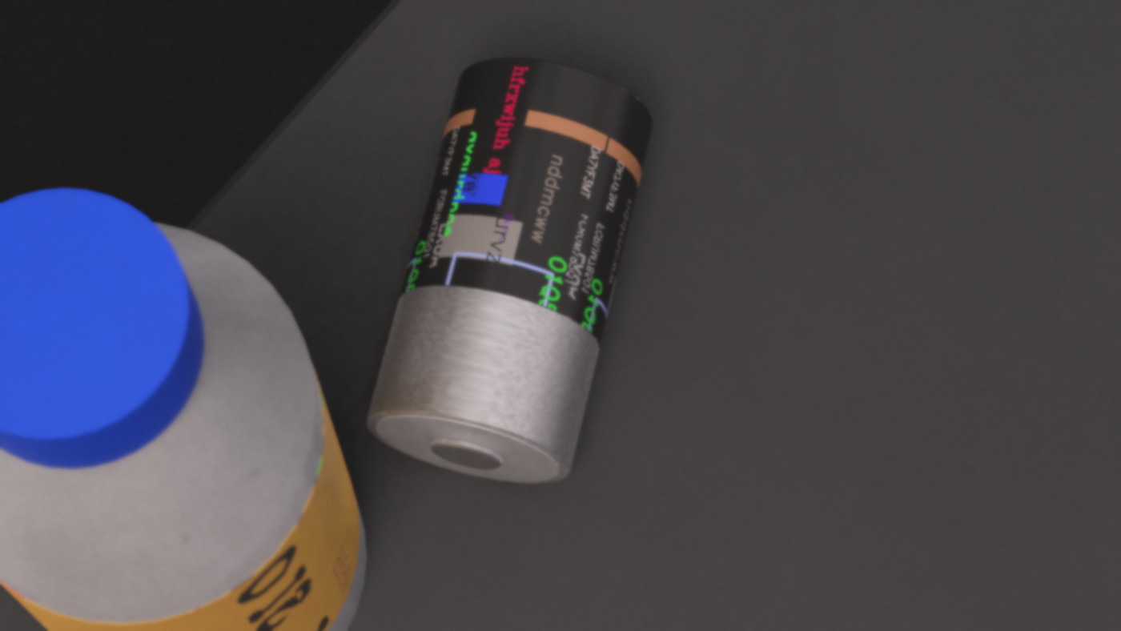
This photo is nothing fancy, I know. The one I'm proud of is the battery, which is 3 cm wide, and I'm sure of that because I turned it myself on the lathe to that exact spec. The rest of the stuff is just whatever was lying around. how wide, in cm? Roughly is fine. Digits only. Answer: 3
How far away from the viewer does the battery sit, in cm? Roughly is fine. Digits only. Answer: 35
